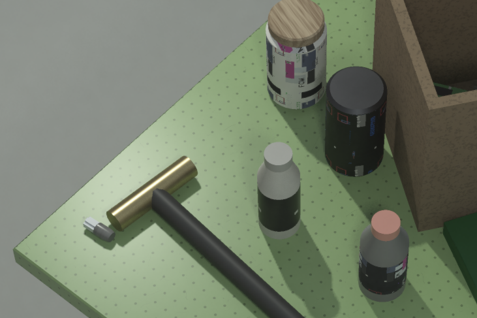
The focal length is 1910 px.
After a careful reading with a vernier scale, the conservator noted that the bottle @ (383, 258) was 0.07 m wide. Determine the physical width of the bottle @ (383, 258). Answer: 0.07 m
